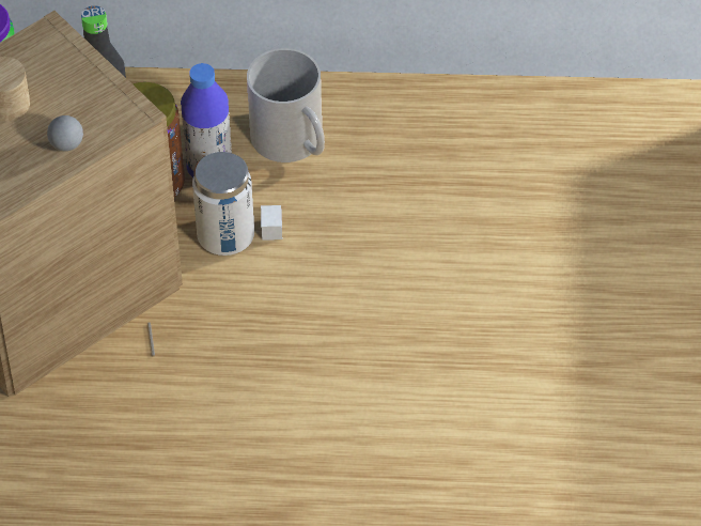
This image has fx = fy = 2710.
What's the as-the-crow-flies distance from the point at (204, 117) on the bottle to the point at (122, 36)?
approximately 1.14 m
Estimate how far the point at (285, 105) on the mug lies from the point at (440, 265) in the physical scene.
approximately 0.27 m
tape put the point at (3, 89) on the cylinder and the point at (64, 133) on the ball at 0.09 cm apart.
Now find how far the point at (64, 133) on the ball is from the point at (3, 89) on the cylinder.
0.09 cm can't be right. It looks like about 0.09 m.
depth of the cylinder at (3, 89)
approximately 3 m
